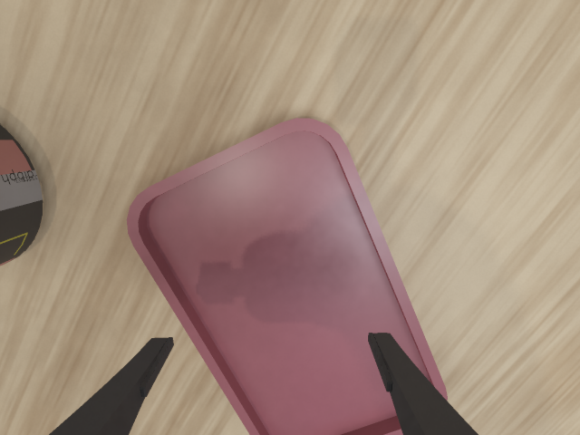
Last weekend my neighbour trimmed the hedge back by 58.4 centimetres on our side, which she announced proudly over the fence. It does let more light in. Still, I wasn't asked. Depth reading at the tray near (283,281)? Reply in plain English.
17 centimetres or so.
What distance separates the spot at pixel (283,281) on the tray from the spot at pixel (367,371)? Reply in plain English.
Around 7.4 centimetres, point to point.
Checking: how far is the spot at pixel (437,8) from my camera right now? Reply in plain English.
Its depth is about 13.8 centimetres.
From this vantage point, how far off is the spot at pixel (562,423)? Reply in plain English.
The depth is 19.4 centimetres.
